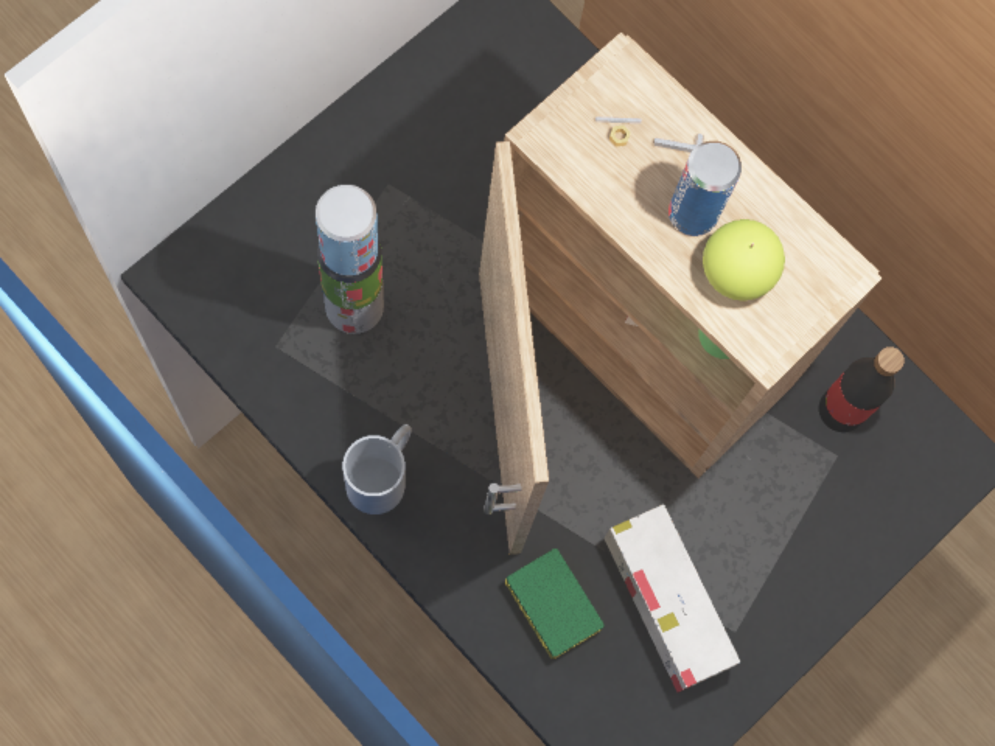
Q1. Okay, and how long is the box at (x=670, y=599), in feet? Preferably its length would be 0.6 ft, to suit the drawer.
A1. 0.7 ft

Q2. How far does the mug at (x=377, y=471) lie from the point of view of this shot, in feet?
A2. 7.1 ft

